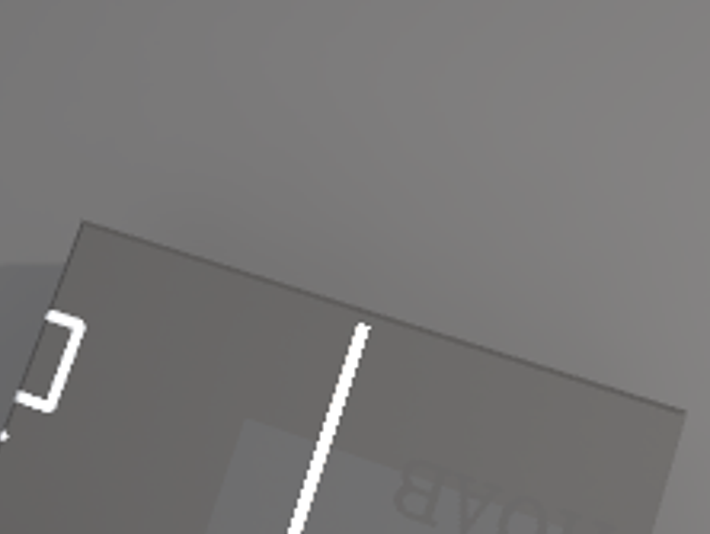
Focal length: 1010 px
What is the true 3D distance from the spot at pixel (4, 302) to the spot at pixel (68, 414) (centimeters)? 3.8
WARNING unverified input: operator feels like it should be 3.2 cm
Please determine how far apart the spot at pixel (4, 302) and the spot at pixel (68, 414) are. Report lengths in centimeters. 3.8
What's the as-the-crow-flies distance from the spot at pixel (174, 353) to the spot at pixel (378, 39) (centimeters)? 6.4
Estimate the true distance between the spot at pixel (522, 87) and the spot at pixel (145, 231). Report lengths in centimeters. 6.2
